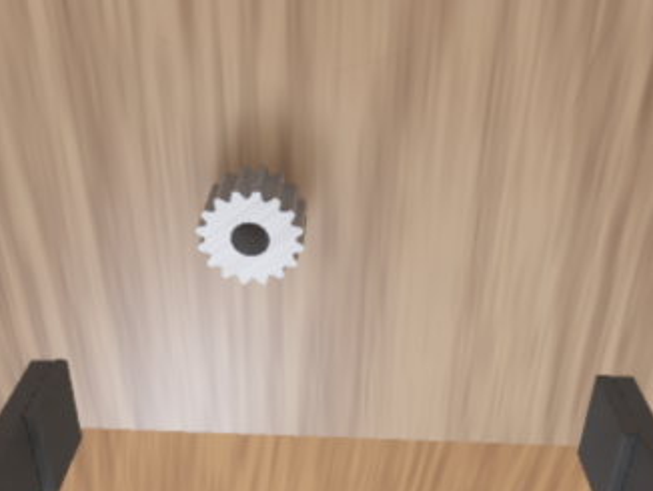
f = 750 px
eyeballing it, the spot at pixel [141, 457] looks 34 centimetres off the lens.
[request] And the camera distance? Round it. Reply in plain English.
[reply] The spot at pixel [141, 457] has a depth from the camera of 28 centimetres.
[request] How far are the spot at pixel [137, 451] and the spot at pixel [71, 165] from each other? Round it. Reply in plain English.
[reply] In the real scene, the spot at pixel [137, 451] and the spot at pixel [71, 165] are separated by 12 centimetres, point to point.
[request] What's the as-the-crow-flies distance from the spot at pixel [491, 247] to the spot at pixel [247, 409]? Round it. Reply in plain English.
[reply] The distance from the spot at pixel [491, 247] to the spot at pixel [247, 409] is 10 centimetres.
